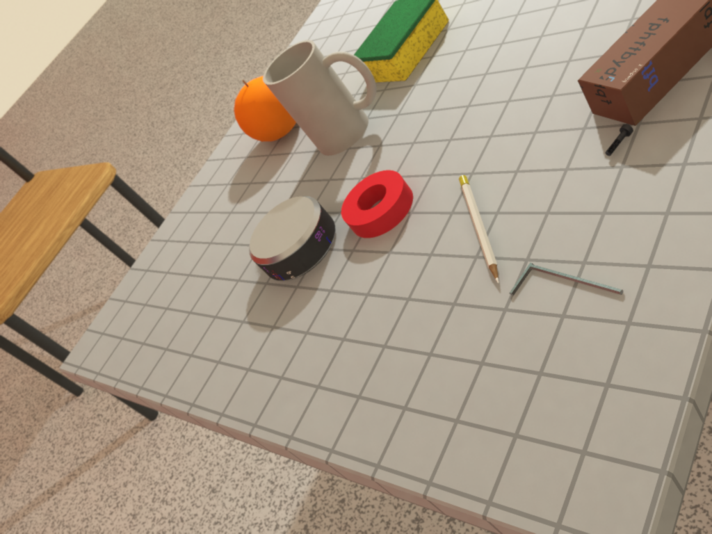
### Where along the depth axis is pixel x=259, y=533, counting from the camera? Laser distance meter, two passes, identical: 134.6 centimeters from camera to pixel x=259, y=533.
134.6 centimeters

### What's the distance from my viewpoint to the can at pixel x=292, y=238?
approx. 68 centimeters

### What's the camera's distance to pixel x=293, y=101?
approx. 75.6 centimeters

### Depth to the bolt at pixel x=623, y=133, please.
approx. 56.5 centimeters

